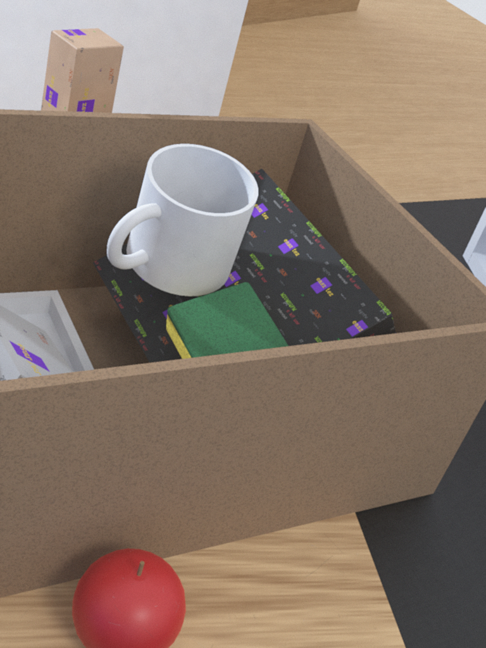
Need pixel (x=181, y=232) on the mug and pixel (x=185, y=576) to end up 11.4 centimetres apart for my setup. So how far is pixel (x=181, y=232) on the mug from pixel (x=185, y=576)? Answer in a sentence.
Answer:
A straight line from pixel (x=181, y=232) on the mug to pixel (x=185, y=576) would be 22.9 centimetres long.
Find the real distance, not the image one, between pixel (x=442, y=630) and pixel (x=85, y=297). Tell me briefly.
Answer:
Pixel (x=442, y=630) and pixel (x=85, y=297) are 40.3 centimetres apart.
